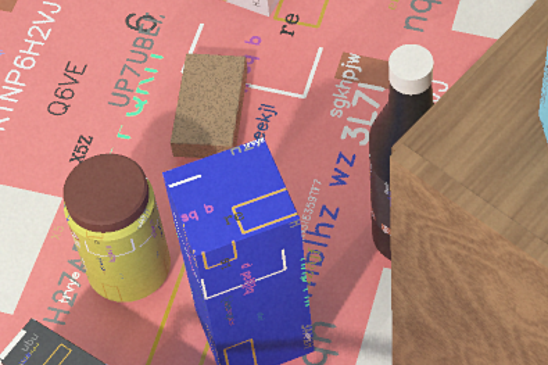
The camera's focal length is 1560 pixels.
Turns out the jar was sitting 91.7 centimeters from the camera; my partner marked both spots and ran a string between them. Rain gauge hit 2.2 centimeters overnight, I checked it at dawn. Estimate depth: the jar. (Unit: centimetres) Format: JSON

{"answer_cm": 91.7}

